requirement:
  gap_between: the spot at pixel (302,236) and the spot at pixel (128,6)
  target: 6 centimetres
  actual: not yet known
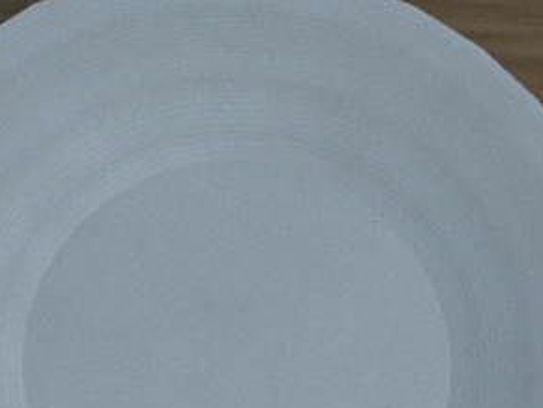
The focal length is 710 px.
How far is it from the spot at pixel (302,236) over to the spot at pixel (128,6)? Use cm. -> 8
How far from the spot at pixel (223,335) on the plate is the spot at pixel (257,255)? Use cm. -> 3
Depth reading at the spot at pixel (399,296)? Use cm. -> 21
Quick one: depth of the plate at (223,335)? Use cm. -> 21
